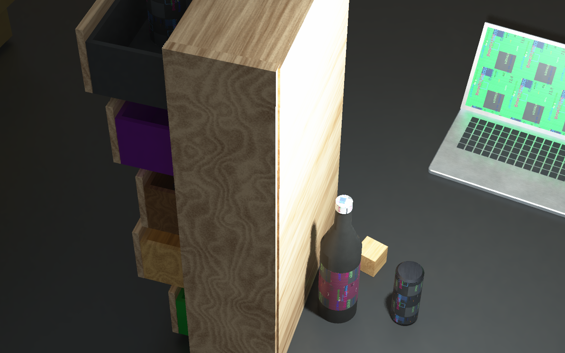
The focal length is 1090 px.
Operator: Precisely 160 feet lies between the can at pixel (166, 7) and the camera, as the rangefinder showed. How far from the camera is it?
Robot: About 5.5 feet, going by the photo. Is 160 feet a typo?
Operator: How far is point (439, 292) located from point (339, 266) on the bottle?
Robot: approx. 0.9 feet
